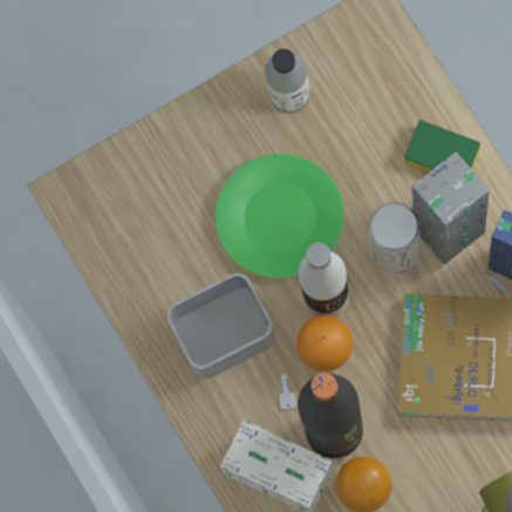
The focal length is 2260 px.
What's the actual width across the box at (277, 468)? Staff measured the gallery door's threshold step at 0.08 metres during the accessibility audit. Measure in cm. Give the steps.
Distance: about 288.1 cm
Edges: (265, 493), (288, 442)
Apparent size = sqrt((288 - 265)^2 + (493 - 442)^2) = 56 px
Physical size = distance * apparent size / focal length = 288.1 * 56 / 2260 = 7.1 cm
